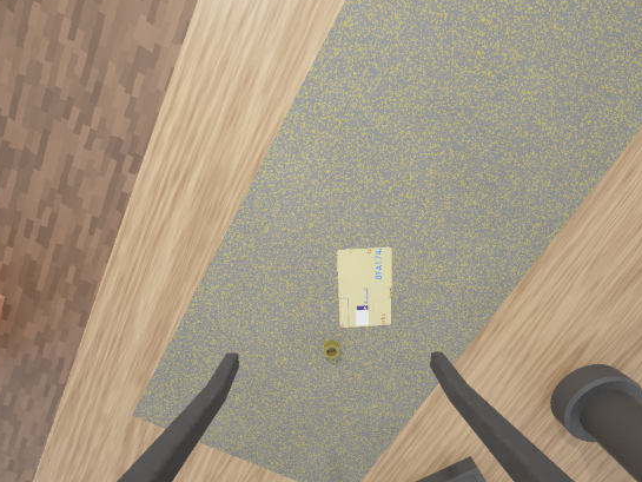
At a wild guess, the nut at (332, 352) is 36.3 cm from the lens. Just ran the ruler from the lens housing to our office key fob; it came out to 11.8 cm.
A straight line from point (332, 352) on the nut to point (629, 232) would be 32.4 cm long.
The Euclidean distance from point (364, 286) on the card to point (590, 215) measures 23.2 cm.
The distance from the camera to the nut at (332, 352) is 28.5 cm.
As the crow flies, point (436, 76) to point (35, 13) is 132.5 cm.
